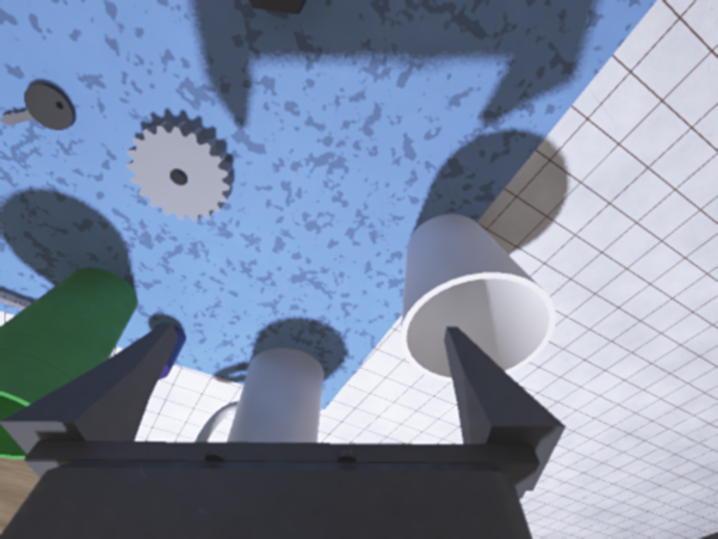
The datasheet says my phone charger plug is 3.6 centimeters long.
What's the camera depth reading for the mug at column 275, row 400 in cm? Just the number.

26.9

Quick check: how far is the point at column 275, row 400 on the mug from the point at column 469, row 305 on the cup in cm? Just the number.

15.3

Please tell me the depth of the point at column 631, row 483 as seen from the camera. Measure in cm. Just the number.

45.2

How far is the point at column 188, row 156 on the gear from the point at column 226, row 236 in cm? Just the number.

5.9

